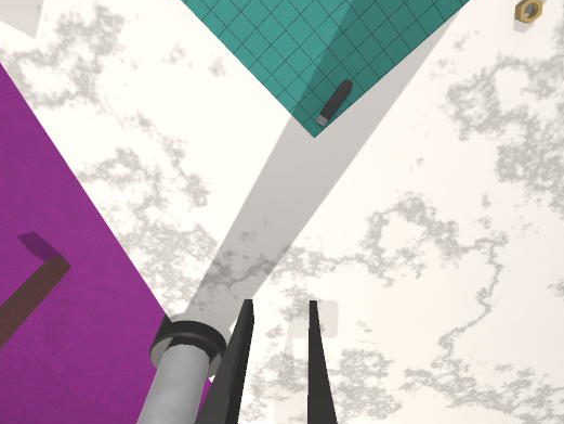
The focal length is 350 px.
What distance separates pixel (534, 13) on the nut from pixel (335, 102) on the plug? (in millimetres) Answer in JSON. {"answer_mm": 166}
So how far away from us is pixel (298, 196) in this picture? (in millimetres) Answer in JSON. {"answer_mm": 347}
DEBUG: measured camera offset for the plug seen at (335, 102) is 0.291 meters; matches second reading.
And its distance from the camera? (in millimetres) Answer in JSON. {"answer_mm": 291}
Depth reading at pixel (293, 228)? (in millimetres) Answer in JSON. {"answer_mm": 366}
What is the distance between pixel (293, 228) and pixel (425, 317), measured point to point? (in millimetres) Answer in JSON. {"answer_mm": 208}
